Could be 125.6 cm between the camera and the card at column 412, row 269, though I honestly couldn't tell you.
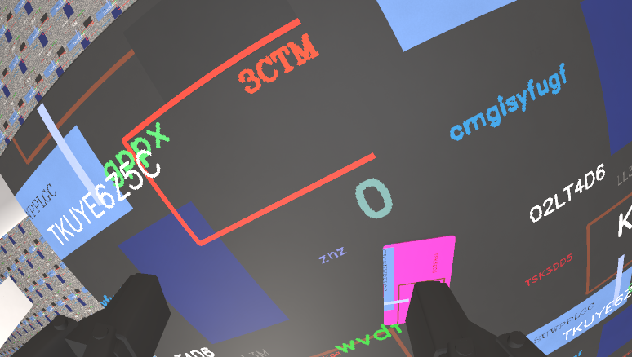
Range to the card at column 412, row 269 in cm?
23.4 centimetres
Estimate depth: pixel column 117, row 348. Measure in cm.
6.5 centimetres
